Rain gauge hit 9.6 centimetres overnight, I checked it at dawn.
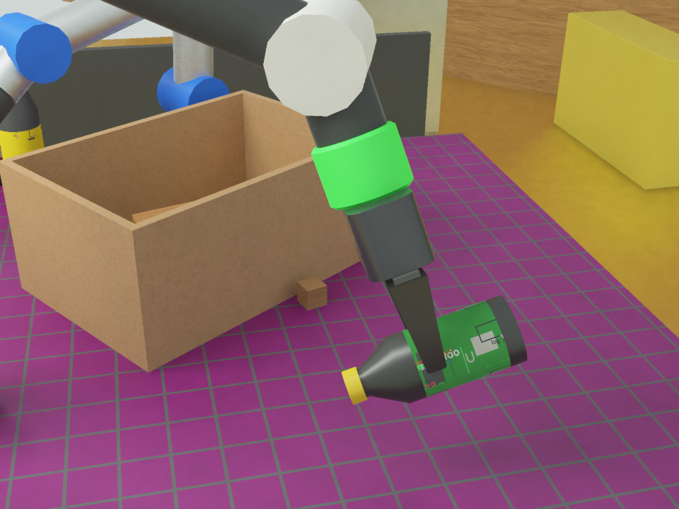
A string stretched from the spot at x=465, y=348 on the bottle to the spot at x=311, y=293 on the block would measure 34.5 centimetres.
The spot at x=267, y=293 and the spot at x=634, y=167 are 282.2 centimetres apart.
